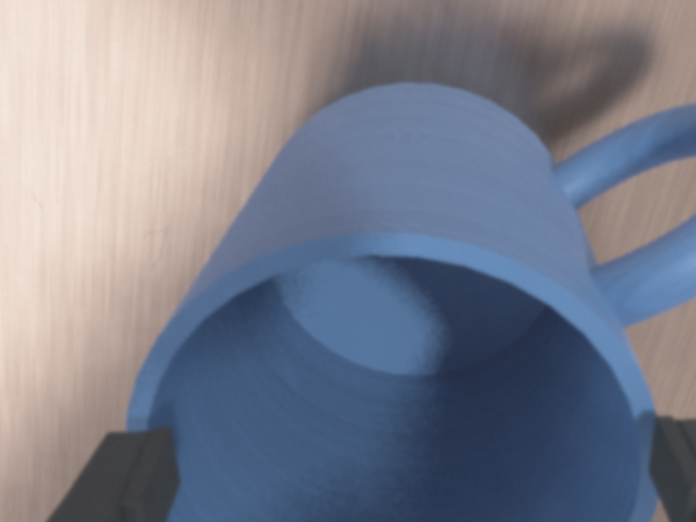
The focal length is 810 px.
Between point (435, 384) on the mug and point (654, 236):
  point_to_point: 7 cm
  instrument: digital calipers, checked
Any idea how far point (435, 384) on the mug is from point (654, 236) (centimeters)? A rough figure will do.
7 cm
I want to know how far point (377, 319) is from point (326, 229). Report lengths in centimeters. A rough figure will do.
11 cm
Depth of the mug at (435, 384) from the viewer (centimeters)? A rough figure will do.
22 cm
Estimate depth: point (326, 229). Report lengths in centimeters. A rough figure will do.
11 cm
